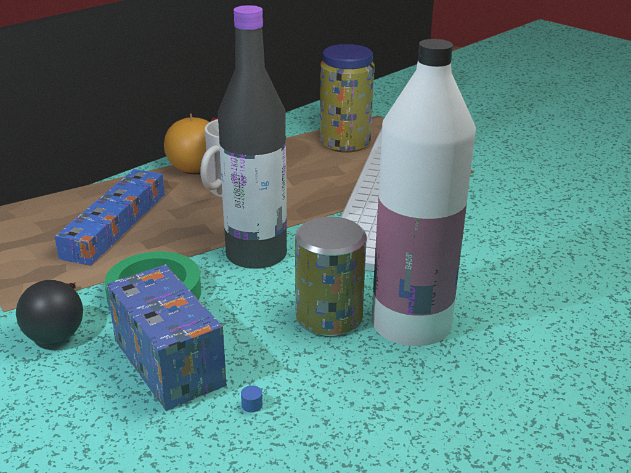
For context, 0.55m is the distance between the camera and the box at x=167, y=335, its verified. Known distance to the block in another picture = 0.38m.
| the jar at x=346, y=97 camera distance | 0.89m |
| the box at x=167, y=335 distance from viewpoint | 0.55m |
